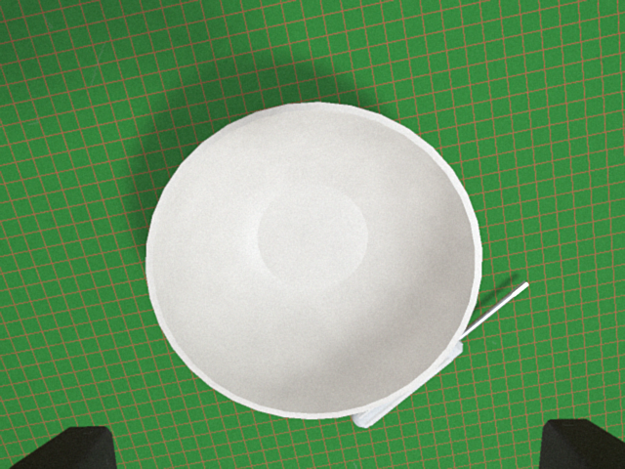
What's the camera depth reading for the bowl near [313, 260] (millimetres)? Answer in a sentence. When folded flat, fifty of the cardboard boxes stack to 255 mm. The distance between the lens and the bowl near [313, 260] is 311 mm.
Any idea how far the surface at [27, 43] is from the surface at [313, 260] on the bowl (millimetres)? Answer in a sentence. A string stretched from the surface at [313, 260] on the bowl to the surface at [27, 43] would measure 179 mm.
